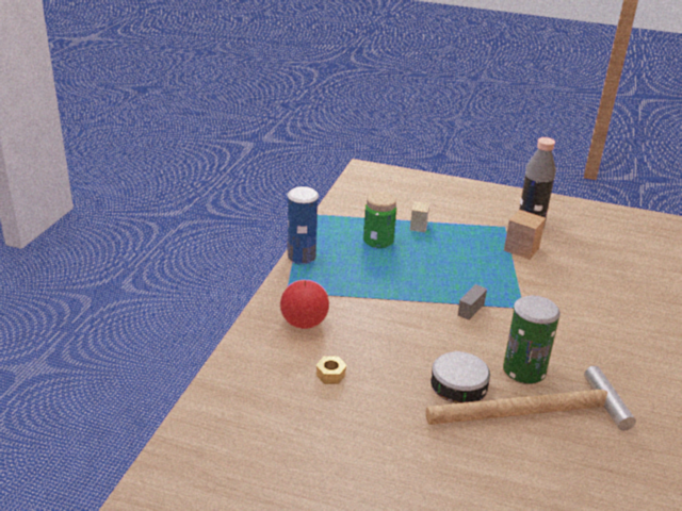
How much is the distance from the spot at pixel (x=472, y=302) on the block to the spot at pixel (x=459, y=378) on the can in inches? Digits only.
7.8
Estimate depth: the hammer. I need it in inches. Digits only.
45
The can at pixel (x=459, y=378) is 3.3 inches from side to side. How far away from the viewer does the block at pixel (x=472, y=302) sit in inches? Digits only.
52.1
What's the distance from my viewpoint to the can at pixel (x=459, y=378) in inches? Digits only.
45.6
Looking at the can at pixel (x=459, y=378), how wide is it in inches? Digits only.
3.3
